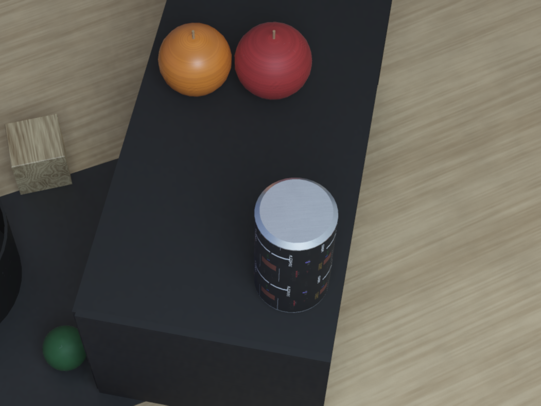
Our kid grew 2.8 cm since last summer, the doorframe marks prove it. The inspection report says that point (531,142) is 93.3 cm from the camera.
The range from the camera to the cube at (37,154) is 86.7 cm.
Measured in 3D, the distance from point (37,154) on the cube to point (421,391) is 34.9 cm.
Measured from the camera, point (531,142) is 93.3 cm away.
